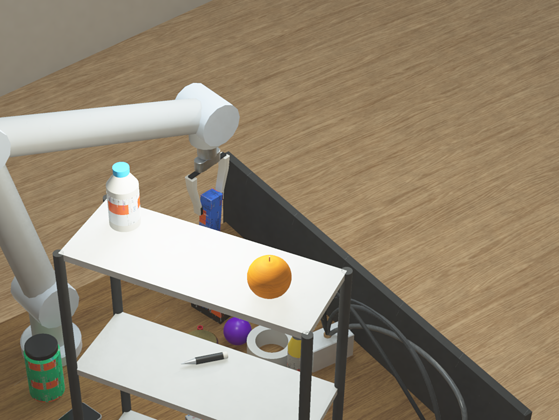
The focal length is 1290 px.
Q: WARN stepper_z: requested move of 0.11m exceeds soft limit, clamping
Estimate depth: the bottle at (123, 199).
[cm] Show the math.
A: Physical span ≈ 5.8 cm
Edges: (106, 198), (138, 195)
Apparent span = √((138 - 106)² + (198 - 195)²) = 32 px
Distance from the camera = focal length × physical span / apparent span = 1290 × 5.8 / 32 = 233.8 cm
